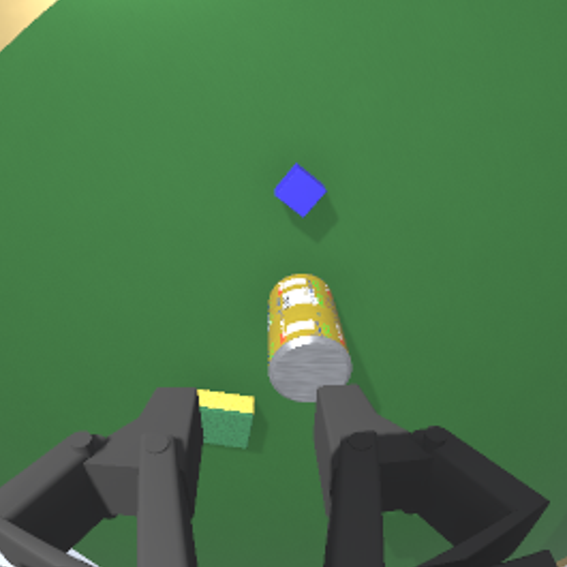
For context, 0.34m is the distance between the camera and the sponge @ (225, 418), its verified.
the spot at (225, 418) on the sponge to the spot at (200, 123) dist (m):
0.237
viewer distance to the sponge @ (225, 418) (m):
0.34
